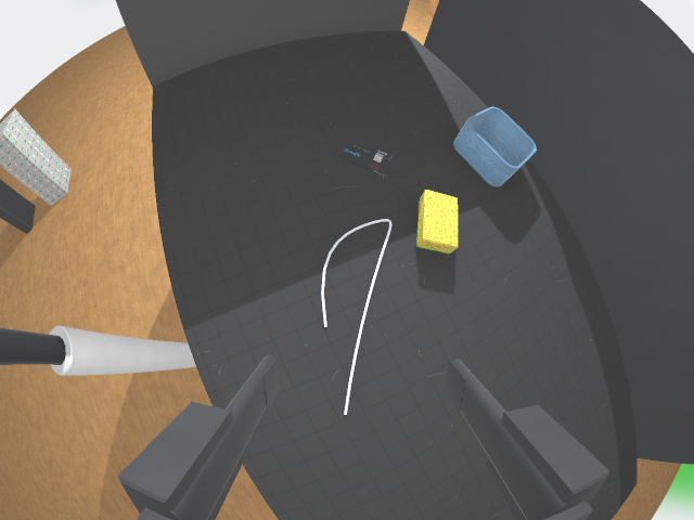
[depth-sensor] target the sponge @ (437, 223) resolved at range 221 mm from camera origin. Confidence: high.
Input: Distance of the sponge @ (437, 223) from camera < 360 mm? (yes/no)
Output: Yes.
